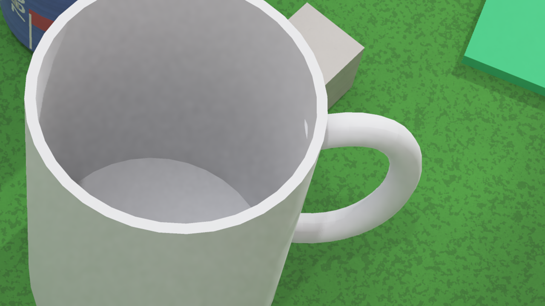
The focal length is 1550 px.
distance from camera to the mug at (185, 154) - 53 cm
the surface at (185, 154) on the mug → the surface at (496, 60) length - 12.5 cm
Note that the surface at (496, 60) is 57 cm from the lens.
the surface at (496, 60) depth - 57 cm
